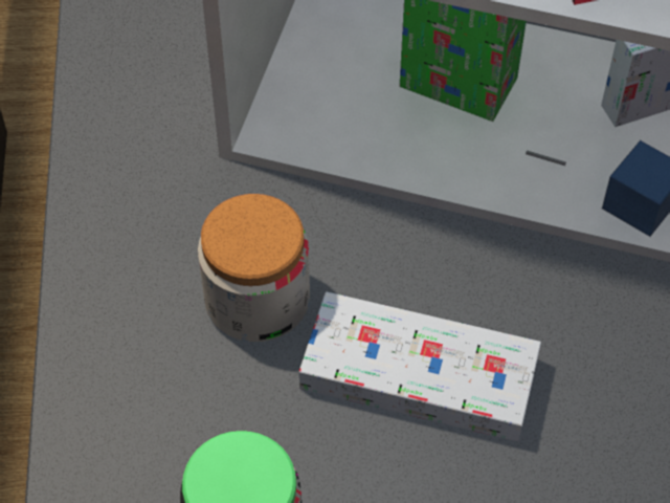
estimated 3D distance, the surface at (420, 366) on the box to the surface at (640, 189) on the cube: 238 millimeters.
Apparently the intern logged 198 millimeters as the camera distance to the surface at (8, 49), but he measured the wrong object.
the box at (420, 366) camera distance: 1150 millimeters.
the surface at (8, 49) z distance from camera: 2376 millimeters.
